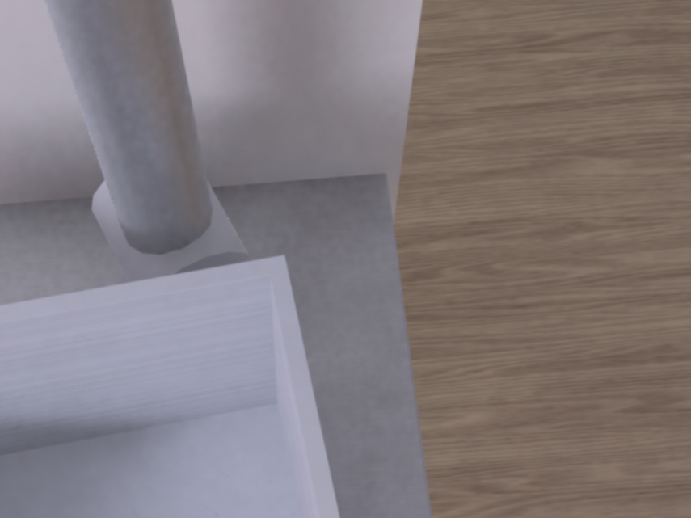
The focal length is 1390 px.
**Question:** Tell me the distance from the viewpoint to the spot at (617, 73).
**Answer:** 217.4 cm

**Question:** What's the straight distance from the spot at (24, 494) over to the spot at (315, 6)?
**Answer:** 37.7 cm

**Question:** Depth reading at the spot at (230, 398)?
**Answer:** 93 cm

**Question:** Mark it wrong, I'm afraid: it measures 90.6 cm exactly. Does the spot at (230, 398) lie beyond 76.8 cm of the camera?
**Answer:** yes

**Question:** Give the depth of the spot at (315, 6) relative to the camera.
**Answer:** 81.6 cm

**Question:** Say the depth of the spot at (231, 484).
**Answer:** 91 cm

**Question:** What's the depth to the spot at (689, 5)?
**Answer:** 217.3 cm

